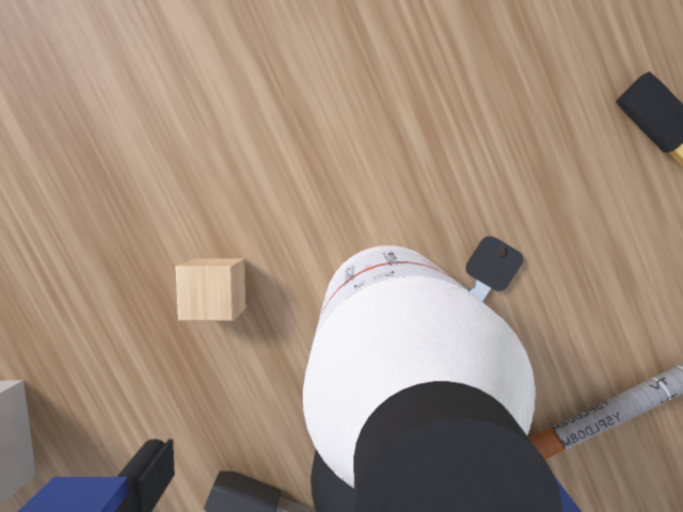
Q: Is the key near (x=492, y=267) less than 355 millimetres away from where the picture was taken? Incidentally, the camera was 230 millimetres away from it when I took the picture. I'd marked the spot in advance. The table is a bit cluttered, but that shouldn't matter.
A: yes
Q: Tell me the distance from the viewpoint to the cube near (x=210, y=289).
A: approximately 211 millimetres
